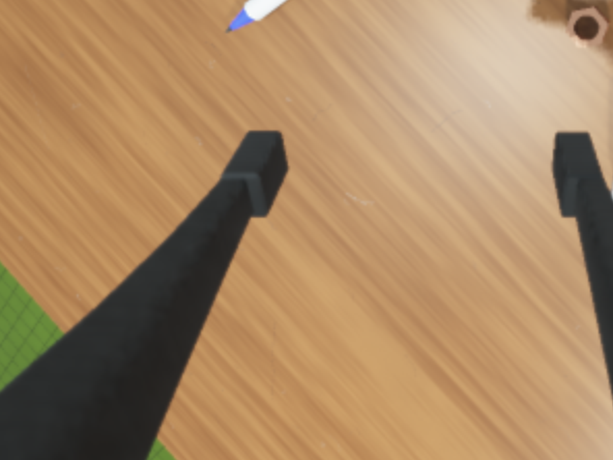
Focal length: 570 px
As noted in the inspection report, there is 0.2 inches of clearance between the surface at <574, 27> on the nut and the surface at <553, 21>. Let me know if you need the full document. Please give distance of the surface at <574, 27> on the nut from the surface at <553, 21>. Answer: 0.2 inches
